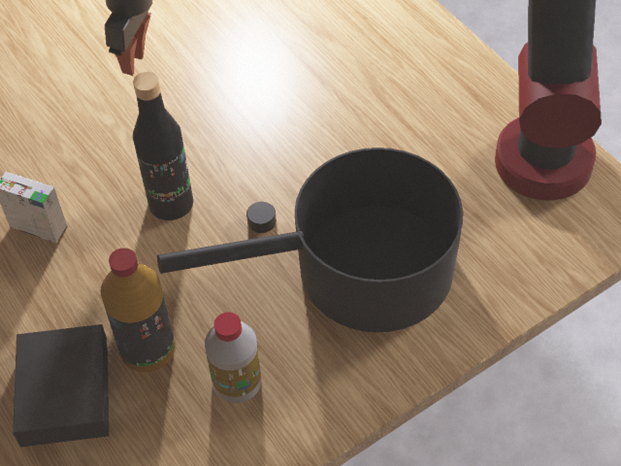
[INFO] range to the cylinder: 148 cm.
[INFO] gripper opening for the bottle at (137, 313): 7 cm.
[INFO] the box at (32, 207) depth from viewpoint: 144 cm.
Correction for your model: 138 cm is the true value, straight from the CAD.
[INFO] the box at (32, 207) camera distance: 138 cm.
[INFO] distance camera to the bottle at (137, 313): 122 cm.
